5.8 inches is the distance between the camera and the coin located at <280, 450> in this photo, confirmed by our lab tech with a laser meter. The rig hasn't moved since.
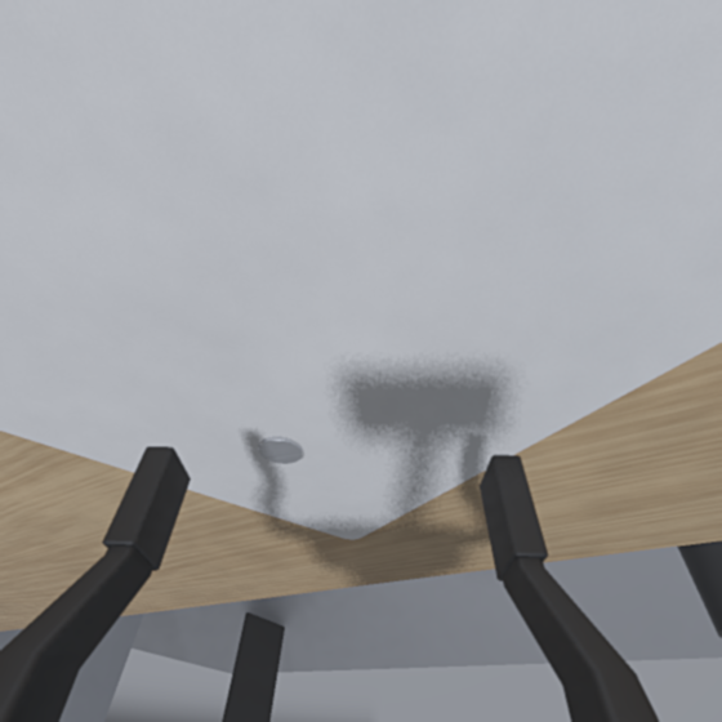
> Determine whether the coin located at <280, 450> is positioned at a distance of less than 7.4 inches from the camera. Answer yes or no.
Yes
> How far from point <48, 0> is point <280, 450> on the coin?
4.8 inches
